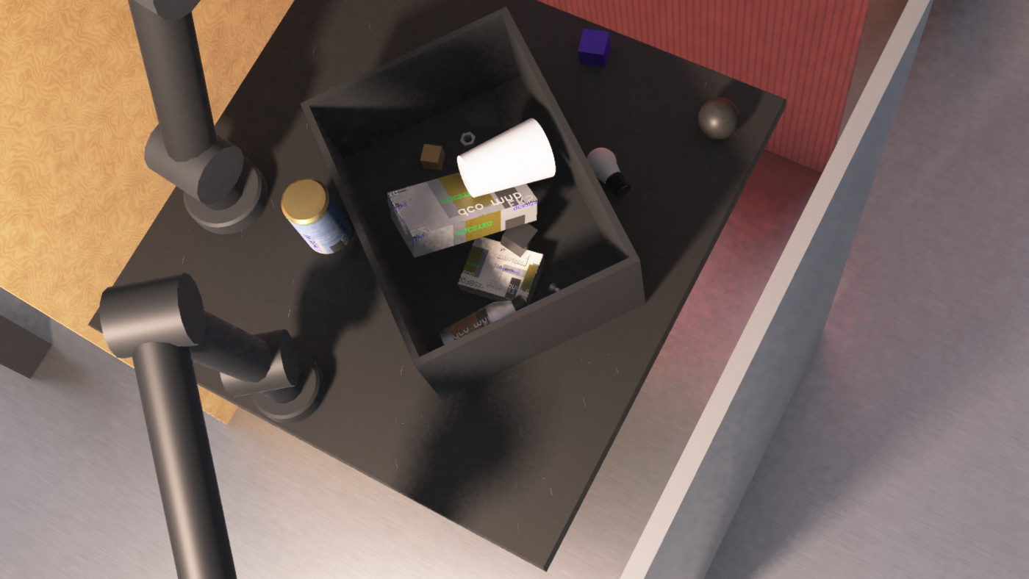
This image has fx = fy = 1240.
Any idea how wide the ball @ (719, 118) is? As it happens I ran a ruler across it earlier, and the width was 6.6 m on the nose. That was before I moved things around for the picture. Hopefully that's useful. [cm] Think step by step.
6.6 m can't be right, so I'll go by the picture.
Distance from the camera ≈ 167.6 cm
Opposite edges: (698, 118), (739, 118)
Size in pixels = 739 − 698 = 41 px
Real size = distance from the camera × size in pixels / focal length = 167.6 × 41 / 1240 = 5.5 cm
